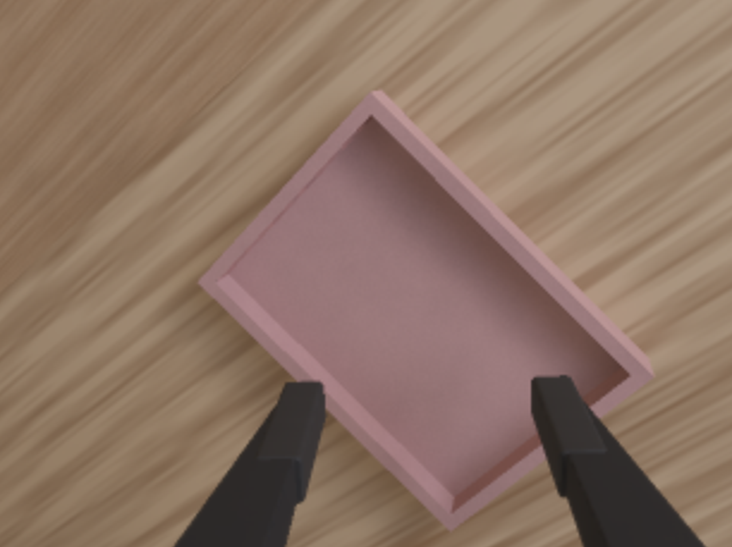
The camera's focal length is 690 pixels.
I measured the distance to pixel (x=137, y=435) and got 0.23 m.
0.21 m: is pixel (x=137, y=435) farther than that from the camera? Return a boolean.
True
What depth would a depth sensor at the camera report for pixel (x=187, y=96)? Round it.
0.19 m.
